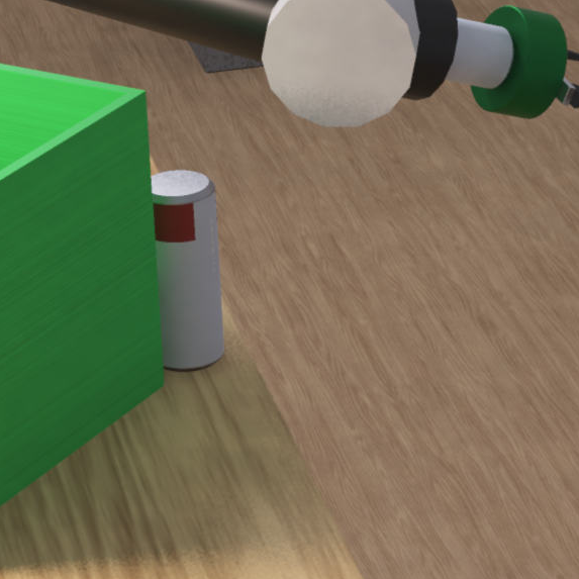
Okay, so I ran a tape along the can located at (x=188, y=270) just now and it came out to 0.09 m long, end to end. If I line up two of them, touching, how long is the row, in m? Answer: 0.18
